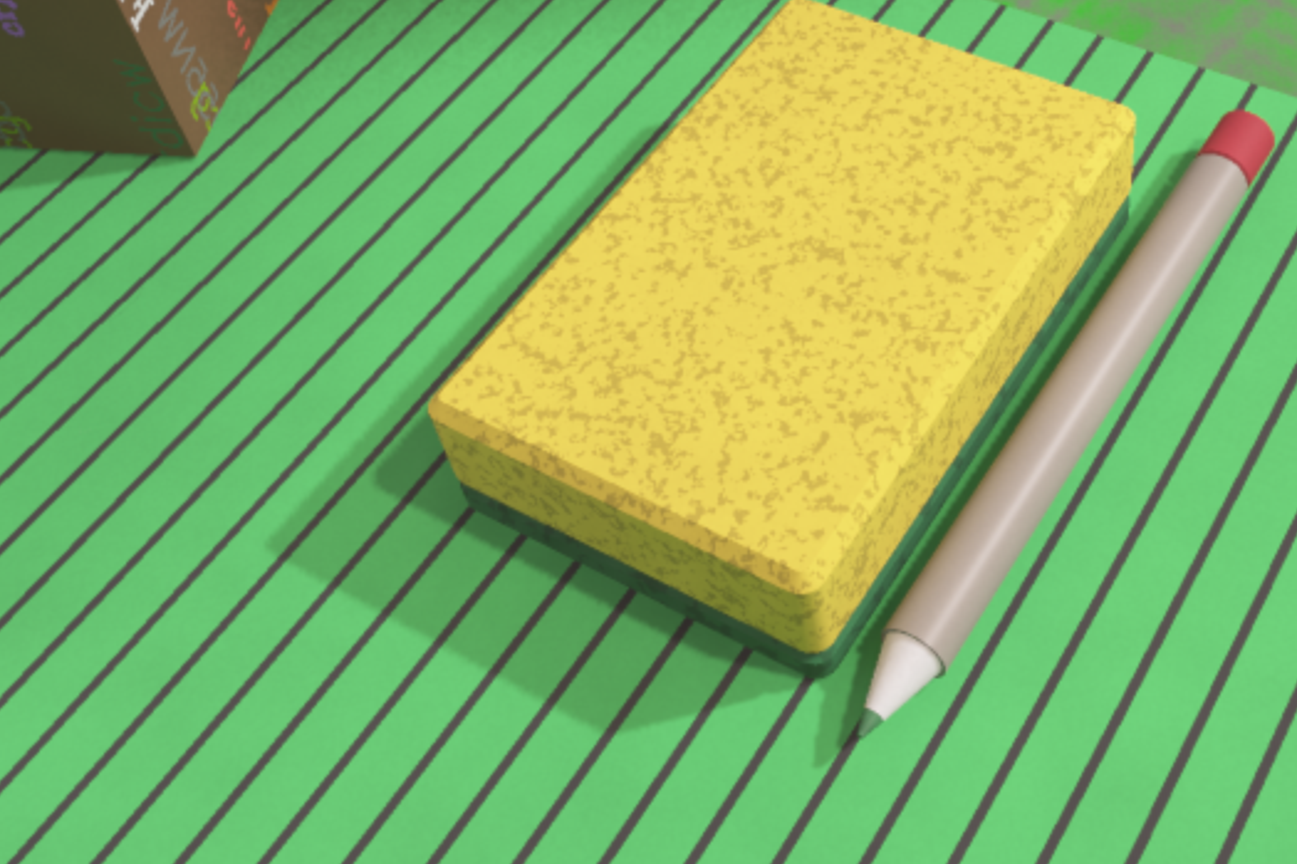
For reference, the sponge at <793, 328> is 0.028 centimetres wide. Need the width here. That 0.028 centimetres doesn't fit this picture. I'd estimate 6.5 centimetres.
